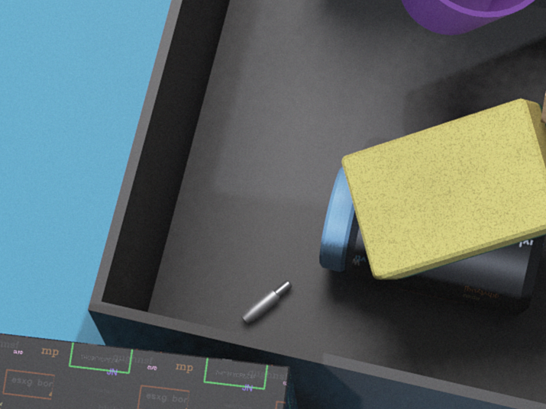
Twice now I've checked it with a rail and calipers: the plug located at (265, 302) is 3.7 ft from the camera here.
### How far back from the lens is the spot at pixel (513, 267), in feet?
3.6

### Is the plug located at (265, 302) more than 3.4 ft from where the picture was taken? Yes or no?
Yes

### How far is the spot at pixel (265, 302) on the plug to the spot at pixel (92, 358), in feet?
0.6

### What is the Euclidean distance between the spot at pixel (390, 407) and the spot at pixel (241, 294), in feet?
0.4

